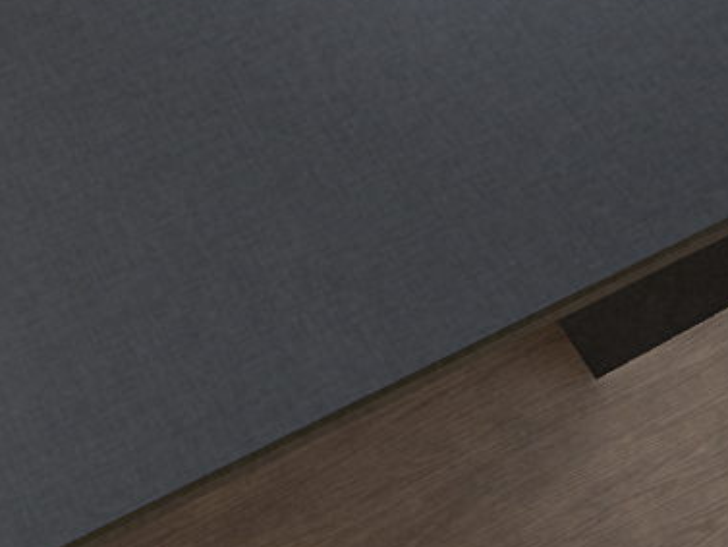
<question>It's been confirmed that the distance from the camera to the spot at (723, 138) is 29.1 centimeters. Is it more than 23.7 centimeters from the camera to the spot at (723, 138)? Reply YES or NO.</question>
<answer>YES</answer>
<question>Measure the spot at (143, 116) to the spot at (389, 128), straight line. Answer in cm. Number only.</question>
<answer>7.6</answer>
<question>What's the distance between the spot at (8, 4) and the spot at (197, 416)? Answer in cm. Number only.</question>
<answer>14.9</answer>
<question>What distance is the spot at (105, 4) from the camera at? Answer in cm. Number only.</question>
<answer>26.9</answer>
